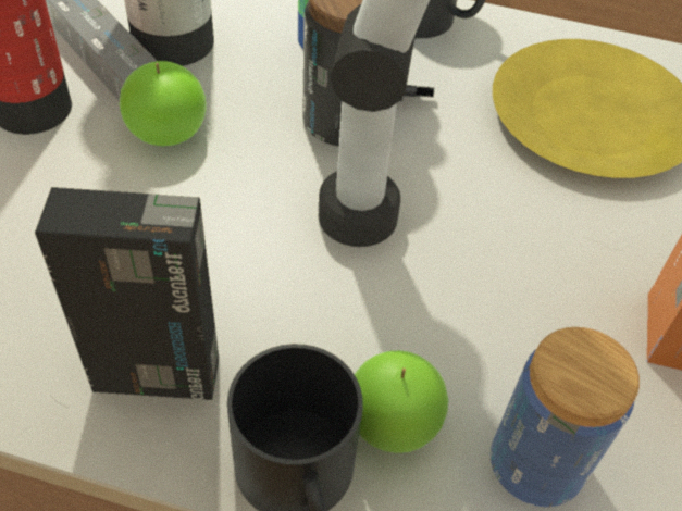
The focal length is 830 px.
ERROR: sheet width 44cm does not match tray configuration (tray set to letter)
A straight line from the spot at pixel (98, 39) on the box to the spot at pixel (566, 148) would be 48cm long.
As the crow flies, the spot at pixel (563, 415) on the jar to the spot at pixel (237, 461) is 21cm.
